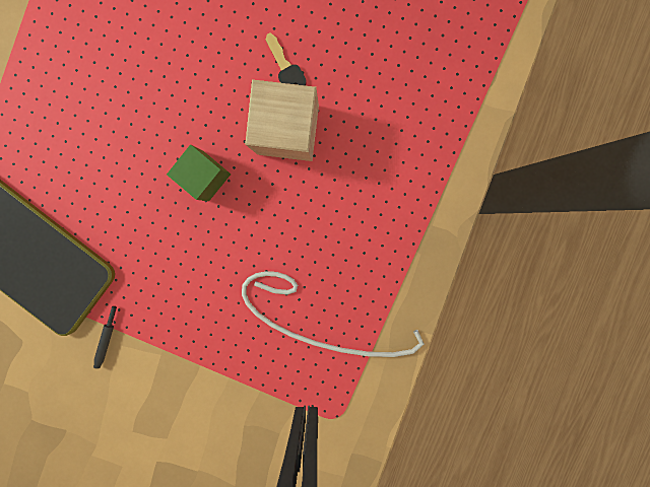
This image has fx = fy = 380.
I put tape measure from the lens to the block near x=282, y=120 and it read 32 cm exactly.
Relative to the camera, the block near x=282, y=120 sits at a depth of 32 cm.
